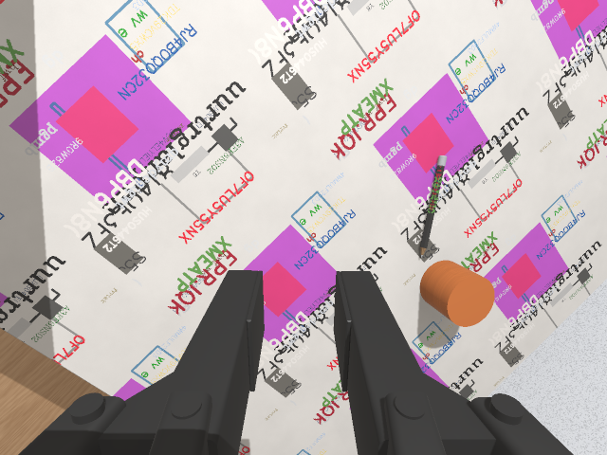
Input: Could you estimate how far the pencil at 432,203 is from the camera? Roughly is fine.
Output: Approx. 38cm.
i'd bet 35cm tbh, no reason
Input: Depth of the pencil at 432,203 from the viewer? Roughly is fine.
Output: Approx. 38cm.
